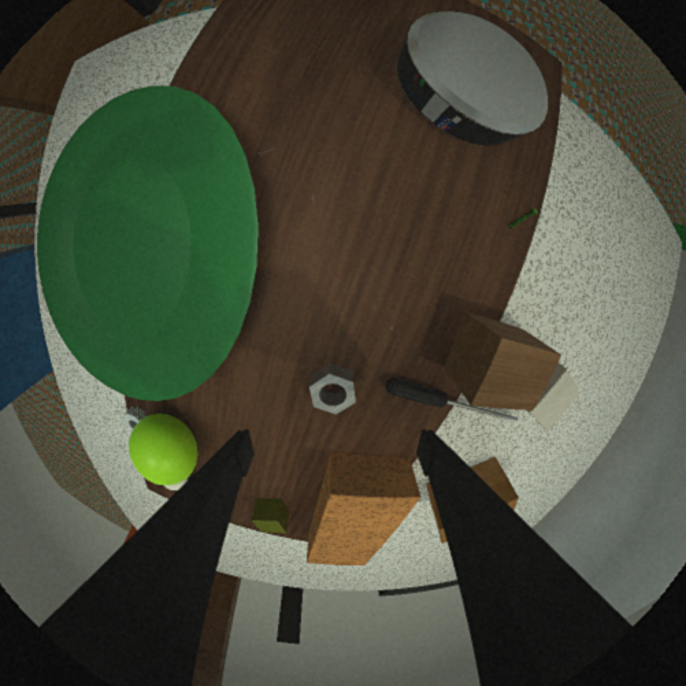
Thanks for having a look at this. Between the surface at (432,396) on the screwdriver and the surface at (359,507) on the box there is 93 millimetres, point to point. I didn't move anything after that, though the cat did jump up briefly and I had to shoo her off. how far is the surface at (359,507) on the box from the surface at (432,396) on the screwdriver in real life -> 93 millimetres
